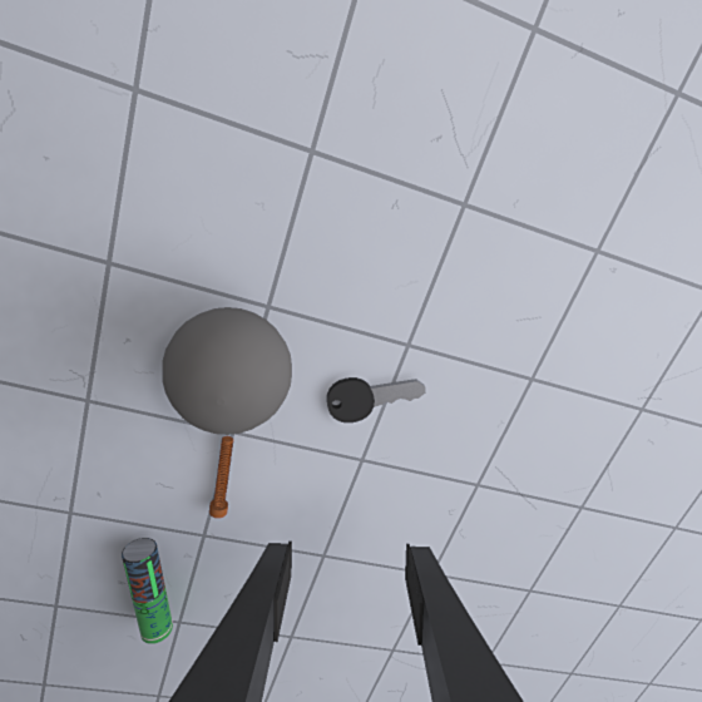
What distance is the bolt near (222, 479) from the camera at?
Approximately 0.207 m.

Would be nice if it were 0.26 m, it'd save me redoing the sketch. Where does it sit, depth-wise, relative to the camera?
Maybe 0.207 m.

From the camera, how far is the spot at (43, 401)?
I'd estimate 0.192 m.

